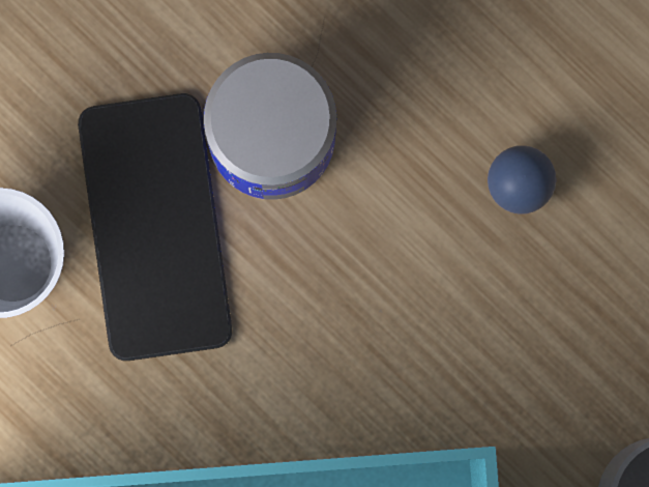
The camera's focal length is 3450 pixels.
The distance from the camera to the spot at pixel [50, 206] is 6.6 feet.
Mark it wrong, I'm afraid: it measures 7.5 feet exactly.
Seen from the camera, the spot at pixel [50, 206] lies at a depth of 7.5 feet.
